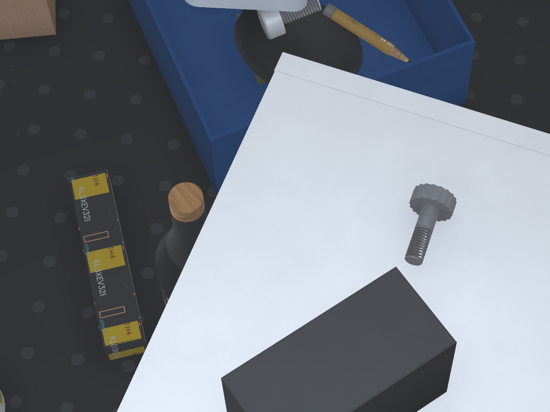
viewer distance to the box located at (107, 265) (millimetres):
1497
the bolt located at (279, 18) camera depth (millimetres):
1573
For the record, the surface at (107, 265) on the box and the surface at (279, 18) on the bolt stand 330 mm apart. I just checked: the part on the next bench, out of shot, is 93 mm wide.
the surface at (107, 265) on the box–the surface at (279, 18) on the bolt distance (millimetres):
330
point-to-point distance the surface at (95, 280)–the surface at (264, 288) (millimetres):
594
